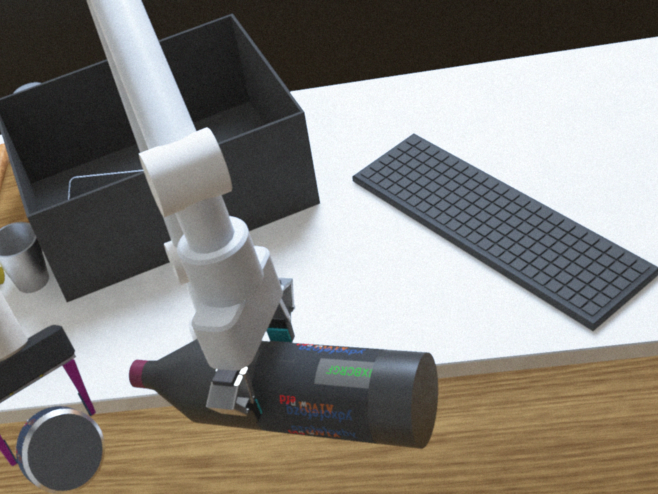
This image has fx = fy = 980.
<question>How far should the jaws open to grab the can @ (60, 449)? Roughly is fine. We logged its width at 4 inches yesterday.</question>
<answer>In reality, the can @ (60, 449) is 4 inches wide.</answer>
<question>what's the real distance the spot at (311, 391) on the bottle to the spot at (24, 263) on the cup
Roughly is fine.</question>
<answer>The distance from the spot at (311, 391) on the bottle to the spot at (24, 263) on the cup is 29 inches.</answer>
